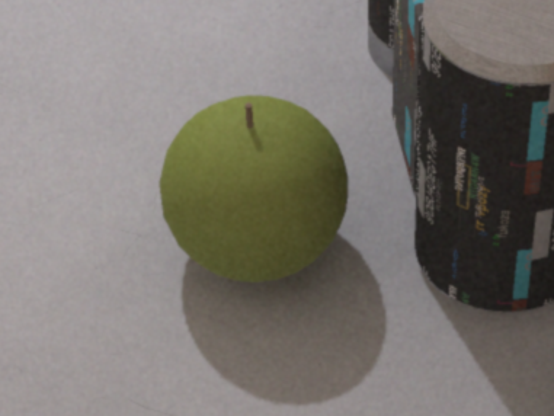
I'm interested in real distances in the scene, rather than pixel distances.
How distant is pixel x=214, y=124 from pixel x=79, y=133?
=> It comes to 10.6 cm.
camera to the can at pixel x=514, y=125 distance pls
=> Looks like 55.3 cm.
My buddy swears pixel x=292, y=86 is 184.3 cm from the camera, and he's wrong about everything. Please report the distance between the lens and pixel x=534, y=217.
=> Approximately 58.5 cm.
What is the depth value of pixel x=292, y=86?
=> Pixel x=292, y=86 sits about 71.4 cm away.
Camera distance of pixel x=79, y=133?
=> That's 70 cm.
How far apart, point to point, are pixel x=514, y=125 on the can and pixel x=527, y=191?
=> 3.1 cm
